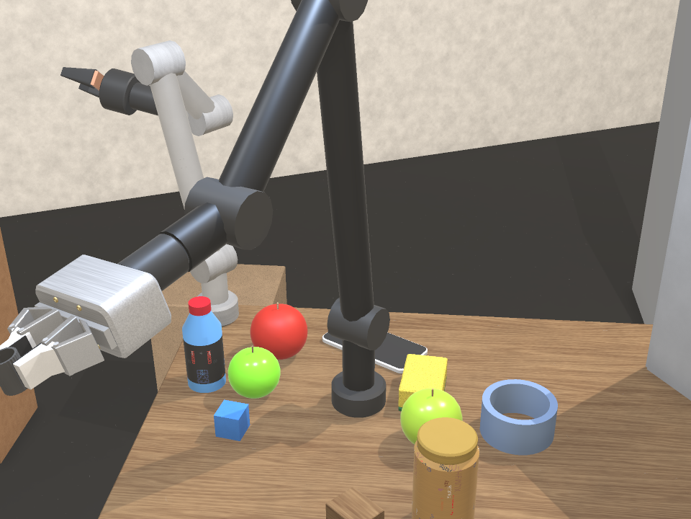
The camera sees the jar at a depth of 37 inches.
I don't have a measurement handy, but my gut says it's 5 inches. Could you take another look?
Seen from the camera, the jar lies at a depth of 37 inches.
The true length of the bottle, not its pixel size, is 5 inches.
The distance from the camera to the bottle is 48 inches.
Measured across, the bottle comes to 2 inches.
